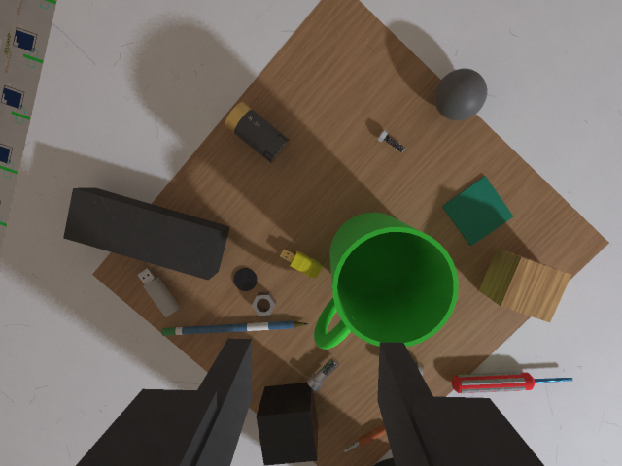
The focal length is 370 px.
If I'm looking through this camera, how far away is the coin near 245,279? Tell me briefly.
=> Roughly 34.7 cm from the viewpoint.
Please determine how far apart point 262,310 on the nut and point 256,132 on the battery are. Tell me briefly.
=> 16.1 cm or so.
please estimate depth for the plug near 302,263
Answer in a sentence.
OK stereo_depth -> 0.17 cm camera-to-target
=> About 33.3 cm, going by the photo. Is 0.17 cm a typo?
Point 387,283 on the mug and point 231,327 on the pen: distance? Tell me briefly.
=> Around 15.1 cm.
